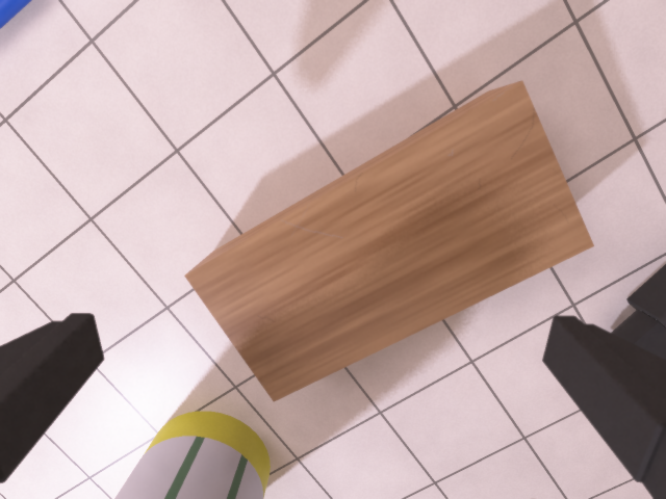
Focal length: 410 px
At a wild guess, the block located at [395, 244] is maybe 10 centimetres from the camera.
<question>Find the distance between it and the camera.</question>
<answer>I'd estimate 12 centimetres.</answer>
